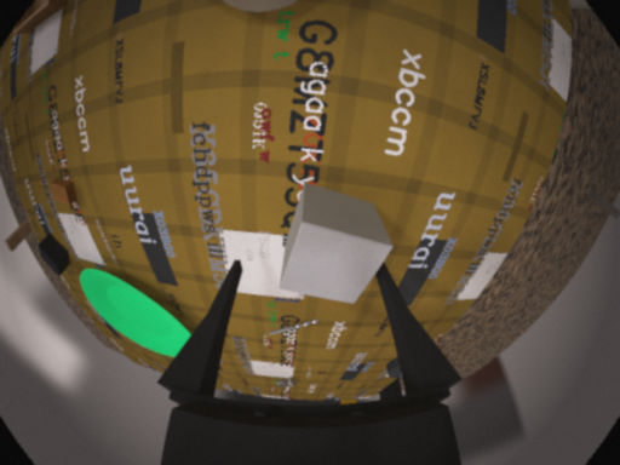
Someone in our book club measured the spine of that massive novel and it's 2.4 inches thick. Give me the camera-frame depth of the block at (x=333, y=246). 4.6 inches.
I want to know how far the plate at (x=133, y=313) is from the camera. 10.3 inches.
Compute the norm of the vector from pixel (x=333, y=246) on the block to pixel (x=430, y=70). 5.1 inches.
